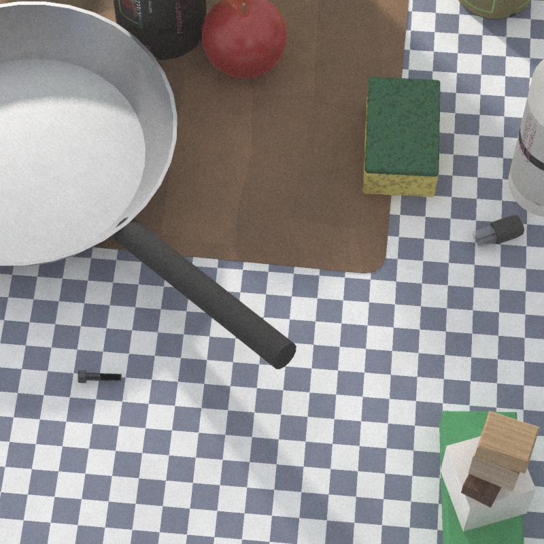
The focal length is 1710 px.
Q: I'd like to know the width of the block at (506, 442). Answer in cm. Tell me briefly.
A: Probably around 3.3 cm.
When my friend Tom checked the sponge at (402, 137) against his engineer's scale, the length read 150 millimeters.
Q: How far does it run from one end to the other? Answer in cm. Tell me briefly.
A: 15 cm.
